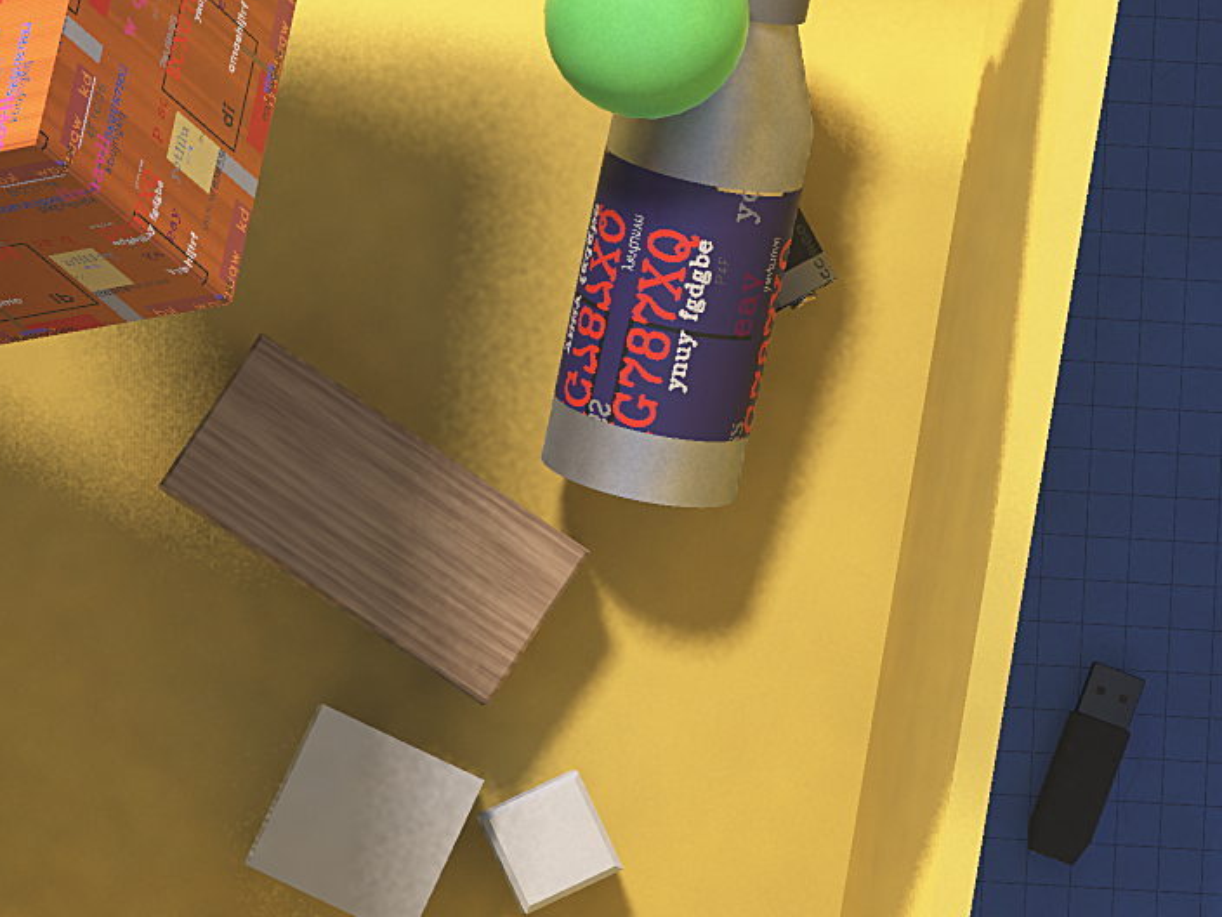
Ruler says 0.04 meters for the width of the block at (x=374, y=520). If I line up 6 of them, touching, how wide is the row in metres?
0.24 metres

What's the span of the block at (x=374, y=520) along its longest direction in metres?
0.08 metres

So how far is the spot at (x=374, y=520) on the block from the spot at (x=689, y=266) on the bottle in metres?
0.09 metres

